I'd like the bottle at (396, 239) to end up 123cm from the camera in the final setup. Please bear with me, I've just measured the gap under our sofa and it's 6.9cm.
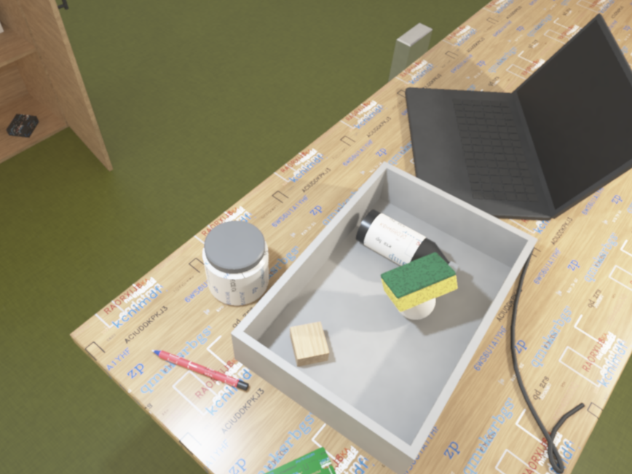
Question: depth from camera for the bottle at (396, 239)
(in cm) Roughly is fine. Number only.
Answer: 80

